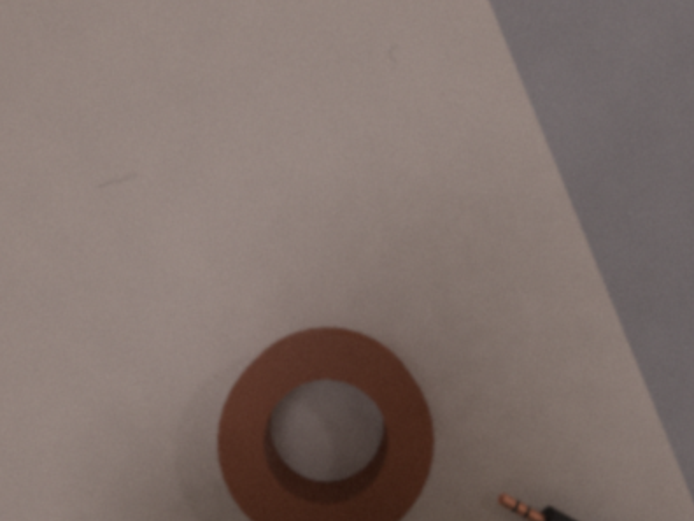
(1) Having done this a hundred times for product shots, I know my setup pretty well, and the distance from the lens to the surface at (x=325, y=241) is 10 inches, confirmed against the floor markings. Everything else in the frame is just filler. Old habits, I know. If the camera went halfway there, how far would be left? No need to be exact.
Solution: 5 inches
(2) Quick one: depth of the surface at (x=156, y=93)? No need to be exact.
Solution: 10 inches
